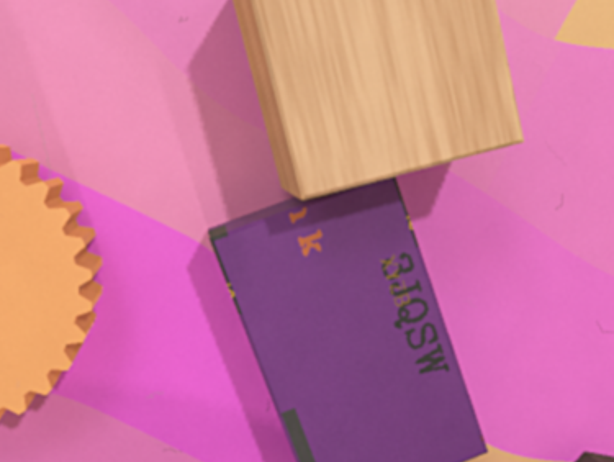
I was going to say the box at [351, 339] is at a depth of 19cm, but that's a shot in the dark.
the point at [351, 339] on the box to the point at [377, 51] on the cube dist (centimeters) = 6.1
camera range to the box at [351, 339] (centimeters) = 18.7
